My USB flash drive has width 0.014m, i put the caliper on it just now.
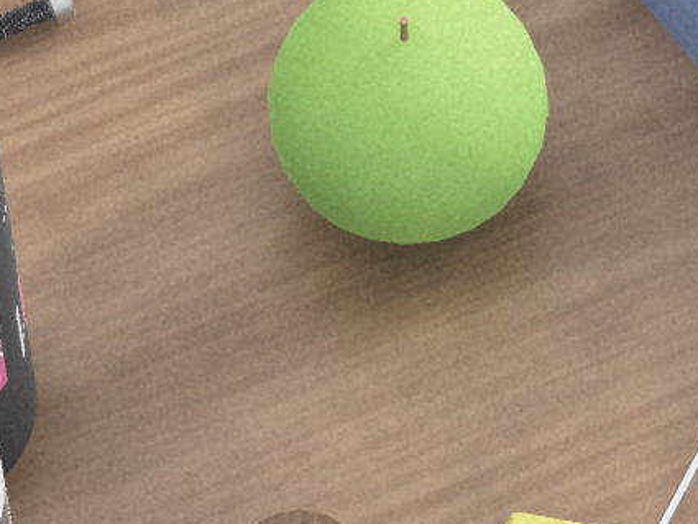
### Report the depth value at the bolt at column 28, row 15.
Approx. 1.88m

